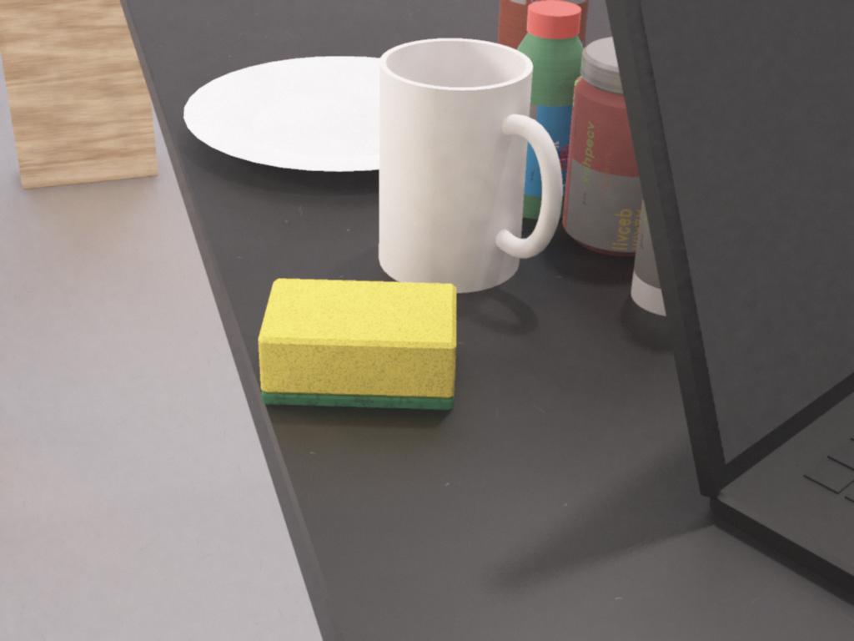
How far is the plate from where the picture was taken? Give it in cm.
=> 86.4 cm
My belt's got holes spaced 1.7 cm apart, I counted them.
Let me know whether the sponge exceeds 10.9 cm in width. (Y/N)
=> N
